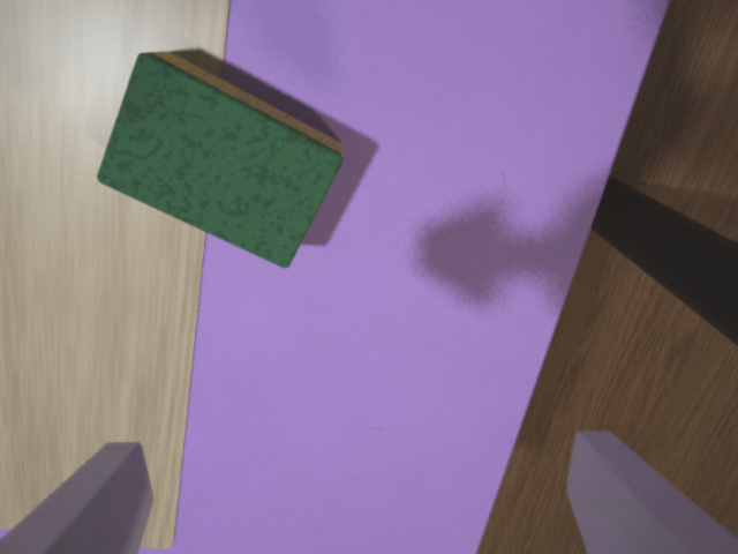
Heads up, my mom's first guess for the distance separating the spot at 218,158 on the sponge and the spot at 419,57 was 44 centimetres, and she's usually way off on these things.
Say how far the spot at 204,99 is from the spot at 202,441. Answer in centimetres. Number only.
19.7

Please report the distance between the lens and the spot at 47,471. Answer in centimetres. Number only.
31.8

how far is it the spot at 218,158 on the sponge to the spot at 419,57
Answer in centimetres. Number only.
9.6

